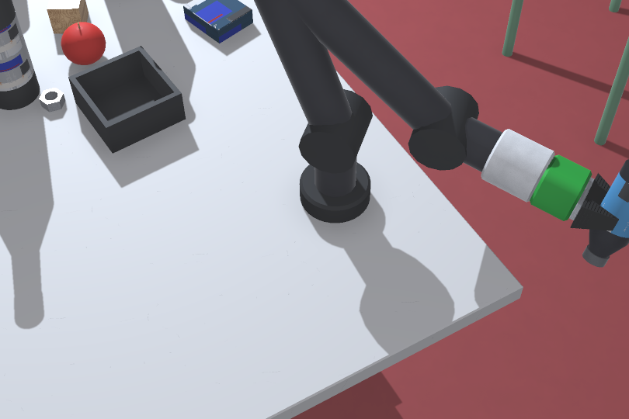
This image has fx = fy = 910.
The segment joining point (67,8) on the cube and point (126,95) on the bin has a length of 19.1 cm.
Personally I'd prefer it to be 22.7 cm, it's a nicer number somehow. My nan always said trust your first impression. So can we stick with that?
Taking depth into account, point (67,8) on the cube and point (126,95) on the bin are 19.1 cm apart.
